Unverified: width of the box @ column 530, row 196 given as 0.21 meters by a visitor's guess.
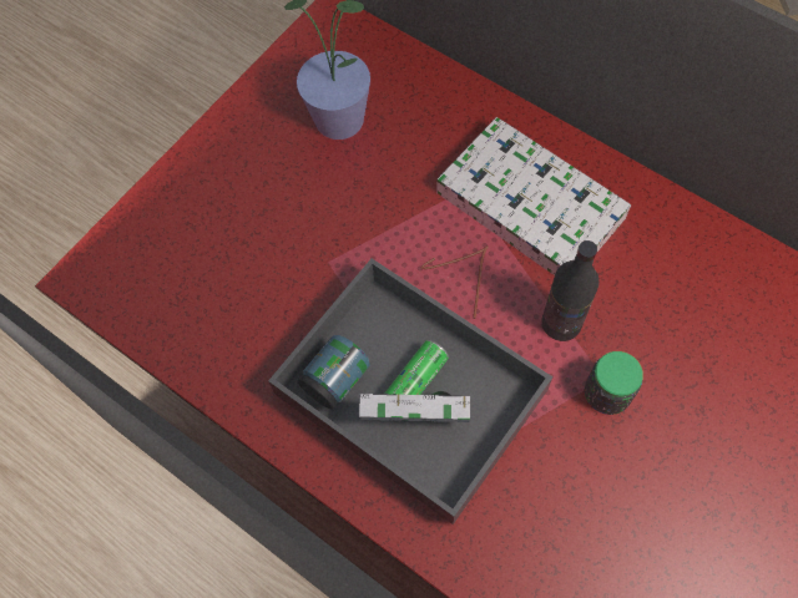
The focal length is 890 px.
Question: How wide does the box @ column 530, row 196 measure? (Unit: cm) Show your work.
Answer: Depth ~ 175.1 cm
Opposite edges: (503, 238), (559, 158)
Span in the image = sqrt((559 - 503)**2 + (238 - 158)**2) = 98 px
Actual span = depth * span in the image / focal length = 175.1 * 98 / 890 = 19.3 cm
